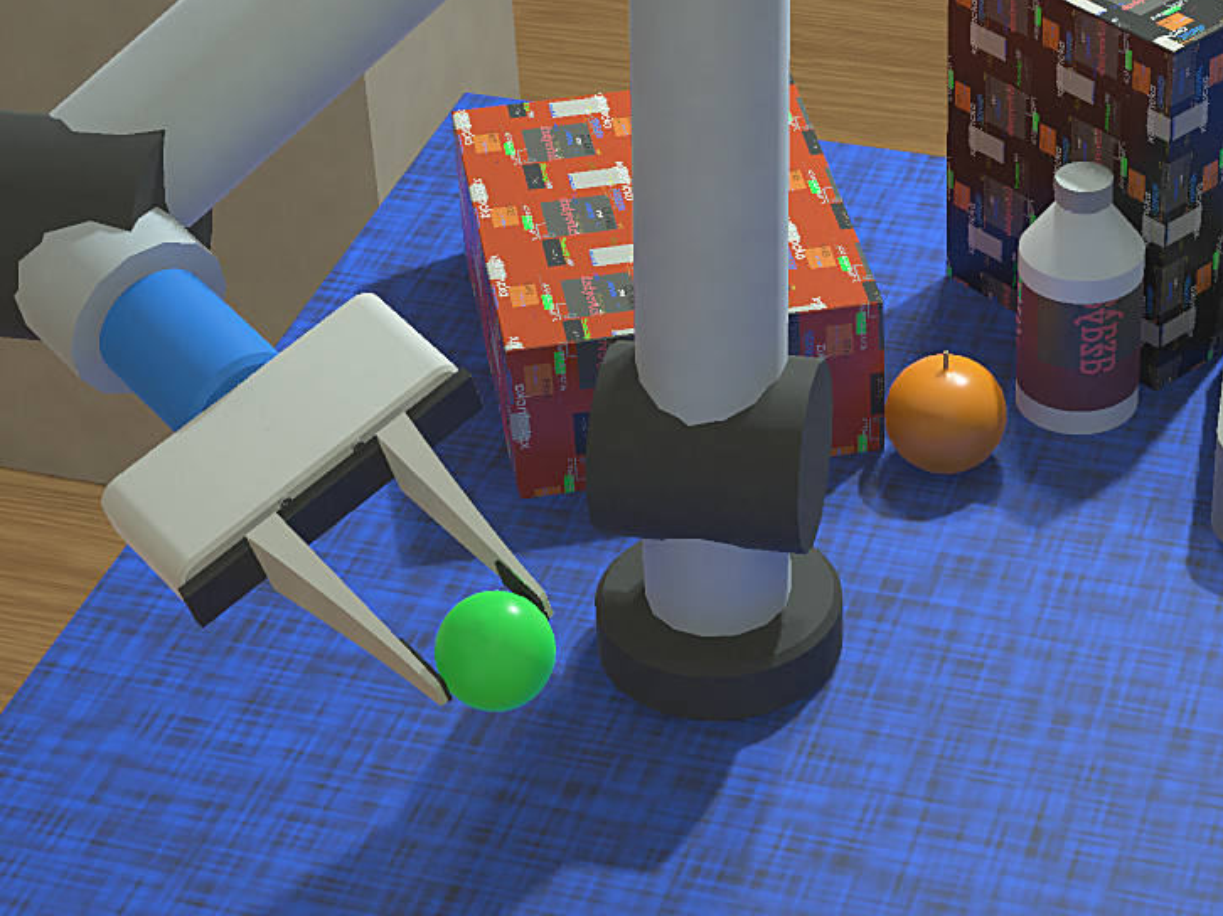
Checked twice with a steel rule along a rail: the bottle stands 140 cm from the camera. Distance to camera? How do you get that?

Distance from the camera ≈ 140.0 cm (from the question)
There's nothing to calculate: the depth is 140.0 cm.
